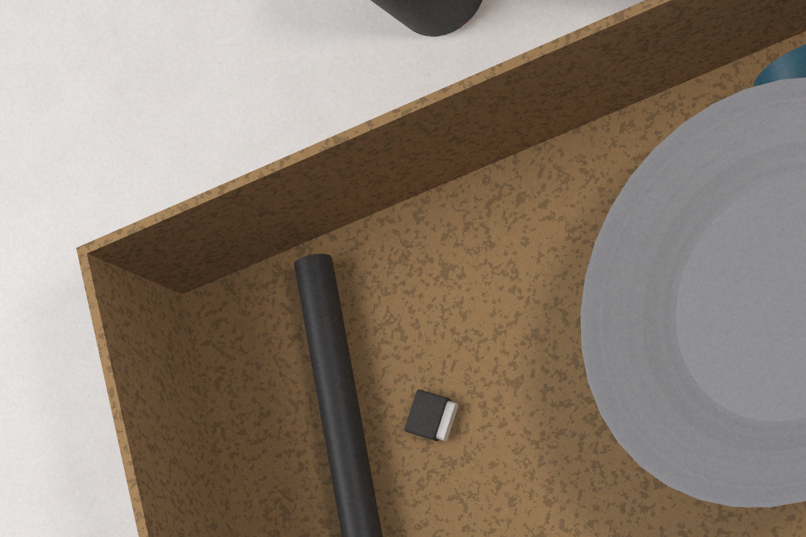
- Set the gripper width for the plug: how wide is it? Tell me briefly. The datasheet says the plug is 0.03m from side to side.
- 0.03m wide.
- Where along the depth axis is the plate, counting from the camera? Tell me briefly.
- Depth: 1.49m.
